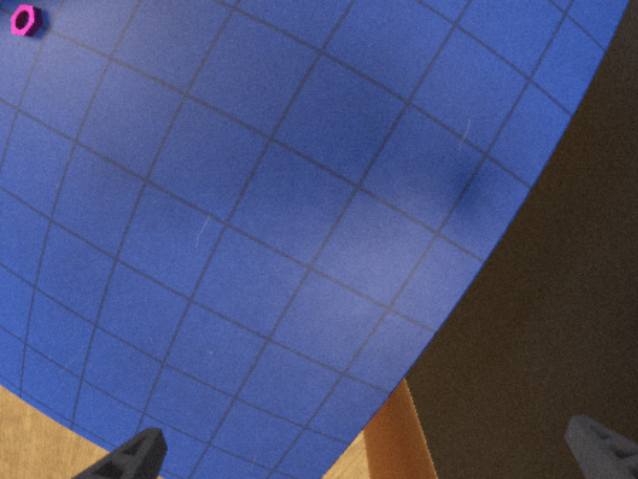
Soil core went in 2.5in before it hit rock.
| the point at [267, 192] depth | 6in |
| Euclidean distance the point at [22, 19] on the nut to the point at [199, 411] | 8in |
